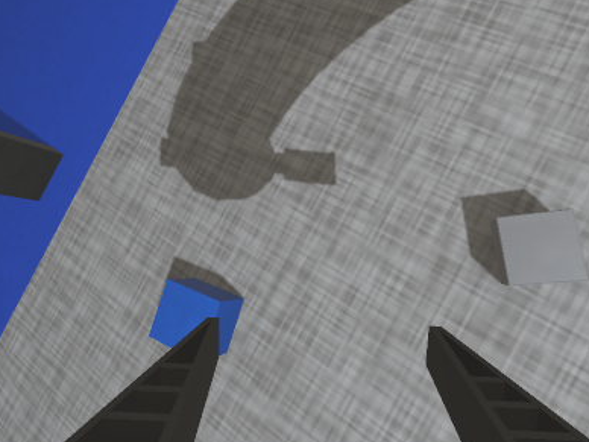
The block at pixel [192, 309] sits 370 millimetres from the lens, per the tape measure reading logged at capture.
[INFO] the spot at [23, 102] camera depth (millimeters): 1856
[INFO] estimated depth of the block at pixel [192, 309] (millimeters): 370
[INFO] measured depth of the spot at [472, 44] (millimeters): 361
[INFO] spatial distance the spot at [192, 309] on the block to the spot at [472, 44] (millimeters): 324
